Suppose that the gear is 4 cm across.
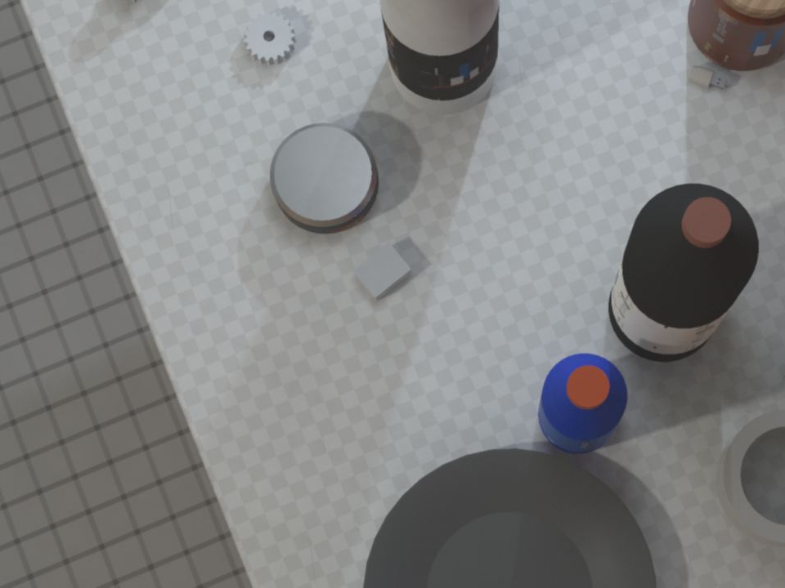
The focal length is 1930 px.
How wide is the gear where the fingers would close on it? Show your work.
True size ~ 4.0 cm, as given
Answer: 4.0 cm
